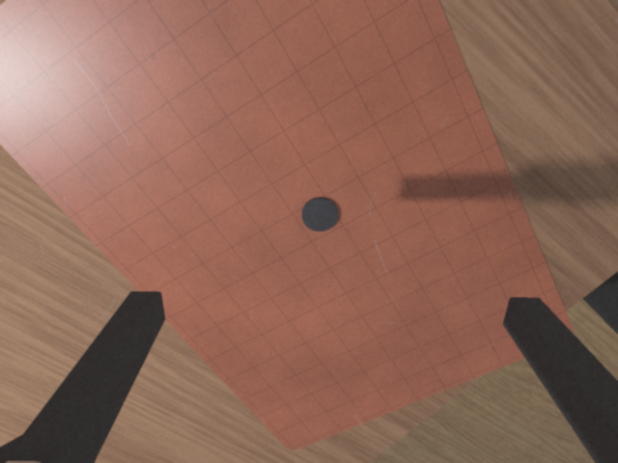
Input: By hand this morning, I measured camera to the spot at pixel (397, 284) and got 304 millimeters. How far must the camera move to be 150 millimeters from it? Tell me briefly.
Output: Going by the figure you gave, it's 154 millimeters.
